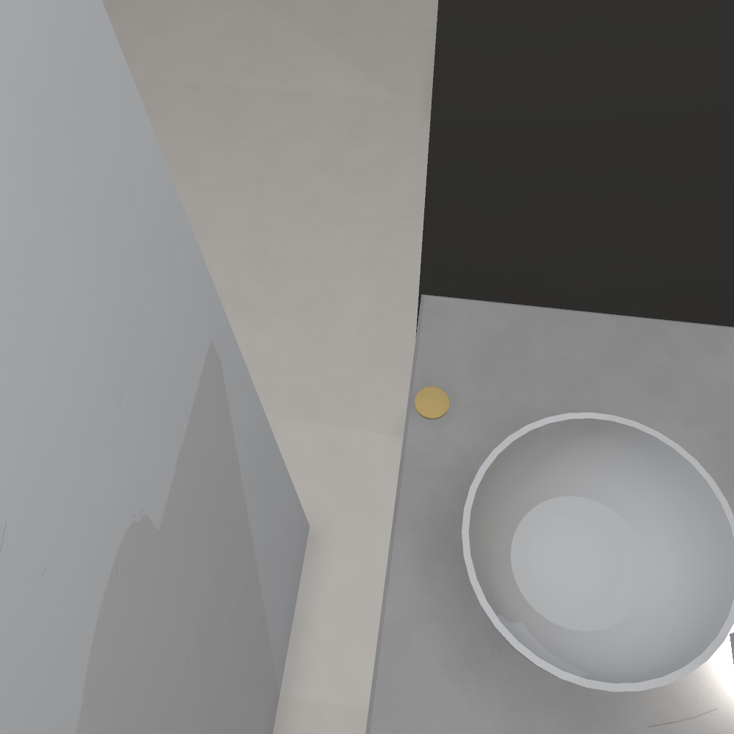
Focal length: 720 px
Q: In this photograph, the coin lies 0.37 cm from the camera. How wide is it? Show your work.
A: 0.37 cm can't be right, so I'll go by the picture.
Distance ~ 38.4 cm
Edge pixels: (420, 391), (443, 414)
Span in pixels = sqrt((443 - 420)**2 + (414 - 391)**2) = 33 px
Real span = distance * span in pixels / focal length = 38.4 * 33 / 720 = 1.8 cm
